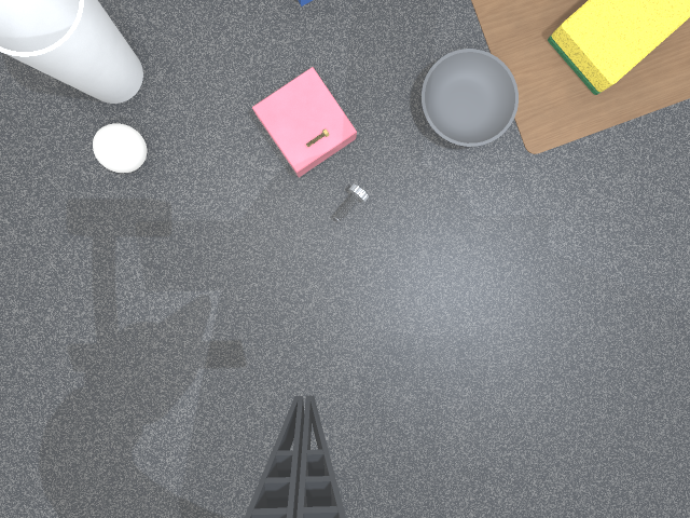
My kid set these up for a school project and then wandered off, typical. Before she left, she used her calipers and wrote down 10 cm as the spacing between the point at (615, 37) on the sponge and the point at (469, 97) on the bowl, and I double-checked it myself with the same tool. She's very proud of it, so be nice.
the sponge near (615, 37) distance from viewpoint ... 27.5 cm
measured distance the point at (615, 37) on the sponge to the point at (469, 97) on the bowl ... 10 cm
